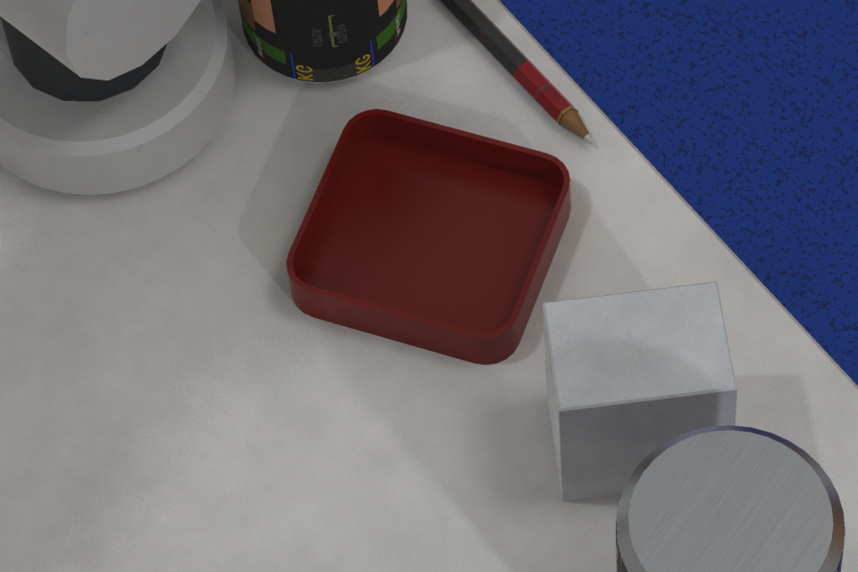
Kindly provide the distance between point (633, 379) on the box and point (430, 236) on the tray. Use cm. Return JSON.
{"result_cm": 14.2}
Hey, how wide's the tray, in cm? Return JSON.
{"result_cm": 9.3}
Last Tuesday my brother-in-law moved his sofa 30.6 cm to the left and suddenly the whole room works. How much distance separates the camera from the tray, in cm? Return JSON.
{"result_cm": 122.5}
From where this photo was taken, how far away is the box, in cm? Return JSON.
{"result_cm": 111.3}
